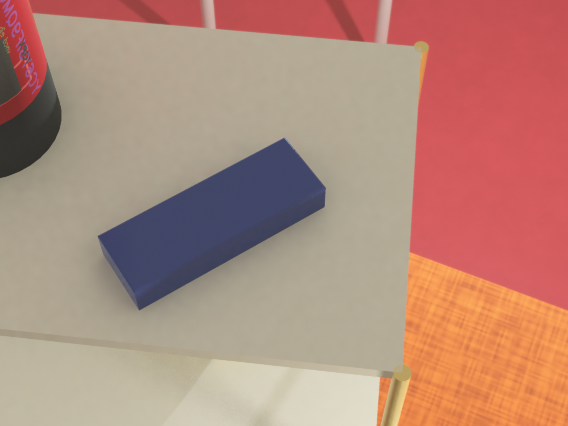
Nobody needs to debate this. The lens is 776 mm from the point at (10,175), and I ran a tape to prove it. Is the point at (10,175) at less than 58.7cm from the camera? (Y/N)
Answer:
N.
